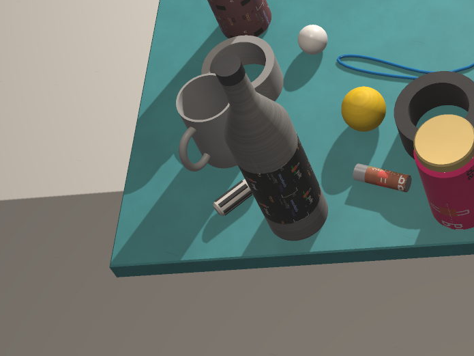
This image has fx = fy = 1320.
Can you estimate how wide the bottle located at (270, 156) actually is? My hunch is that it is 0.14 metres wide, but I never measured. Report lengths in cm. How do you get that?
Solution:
Distance from the camera ≈ 147.6 cm
Opposite edges: (236, 161), (295, 131)
Size in the image = sqrt((295 - 236)^2 + (161 - 131)^2) = 66 px
Physical size = distance from the camera * size in the image / focal length = 147.6 * 66 / 1320 = 7.4 cm
